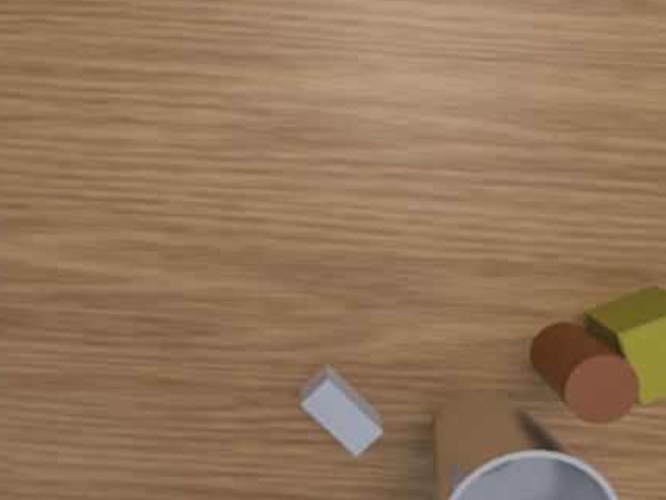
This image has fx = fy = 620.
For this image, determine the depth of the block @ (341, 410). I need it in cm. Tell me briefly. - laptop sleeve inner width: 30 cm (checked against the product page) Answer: 36 cm or so.
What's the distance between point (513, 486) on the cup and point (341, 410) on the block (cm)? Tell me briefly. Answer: Around 12 cm.
